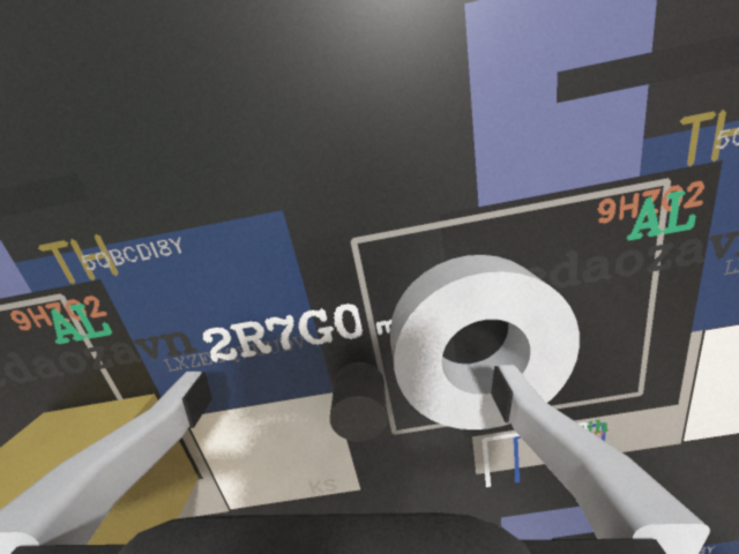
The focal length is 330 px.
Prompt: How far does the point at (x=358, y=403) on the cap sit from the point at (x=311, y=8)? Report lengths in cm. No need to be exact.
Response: 13 centimetres

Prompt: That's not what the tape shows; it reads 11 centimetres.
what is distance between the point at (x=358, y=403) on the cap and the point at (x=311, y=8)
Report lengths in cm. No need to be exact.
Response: 11 centimetres

